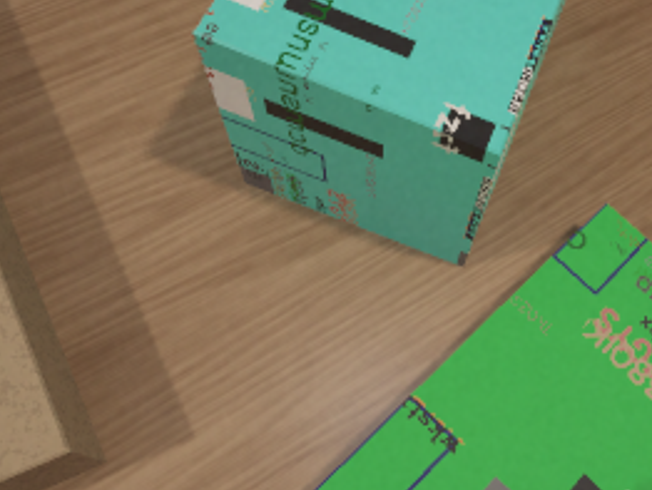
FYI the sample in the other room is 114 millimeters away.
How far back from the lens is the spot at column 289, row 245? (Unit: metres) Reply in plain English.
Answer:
Estimated at 0.253 metres.
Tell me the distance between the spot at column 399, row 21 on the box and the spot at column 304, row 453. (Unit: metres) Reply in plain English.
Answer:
Approximately 0.147 metres.
